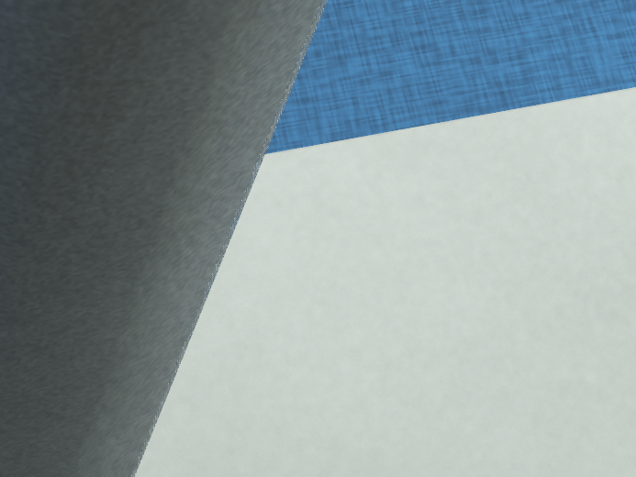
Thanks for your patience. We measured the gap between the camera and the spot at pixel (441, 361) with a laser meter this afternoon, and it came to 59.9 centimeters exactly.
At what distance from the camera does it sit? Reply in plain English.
The camera sees the spot at pixel (441, 361) at a depth of 59.9 centimeters.

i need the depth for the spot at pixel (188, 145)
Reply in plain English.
The spot at pixel (188, 145) has a depth from the camera of 19.2 centimeters.

